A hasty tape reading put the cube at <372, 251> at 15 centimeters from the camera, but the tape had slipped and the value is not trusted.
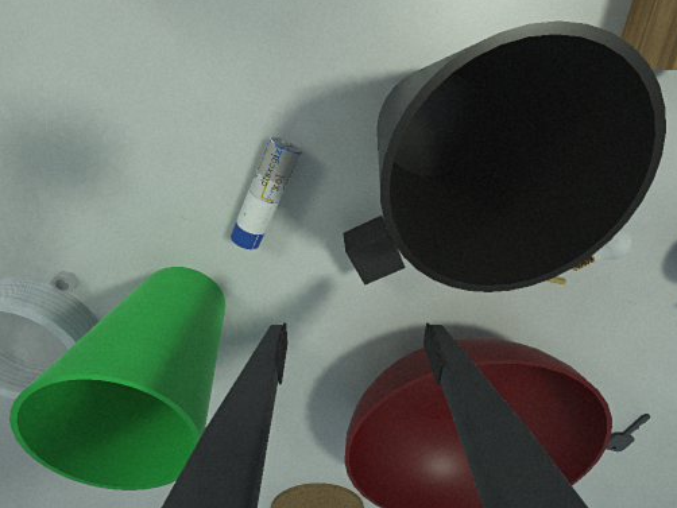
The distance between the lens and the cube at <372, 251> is 20 centimeters.
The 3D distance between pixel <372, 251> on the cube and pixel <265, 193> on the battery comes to 6.8 centimeters.
